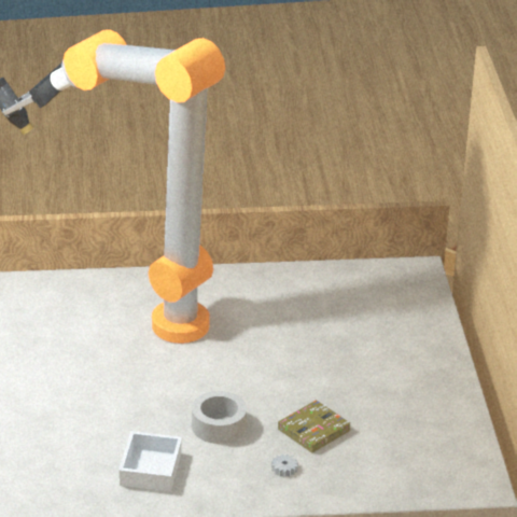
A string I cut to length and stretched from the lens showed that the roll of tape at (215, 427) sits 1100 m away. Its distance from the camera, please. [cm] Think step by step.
1100 m can't be right, so I'll go by the picture.
Real size ~ 10.8 cm
Edges: (192, 417), (246, 417)
Apparent size = 246 - 192 = 54 px
Focal length ~ 2020 px
Distance = focal length * real size / apparent size = 2020 * 10.8 / 54 = 404.0 cm
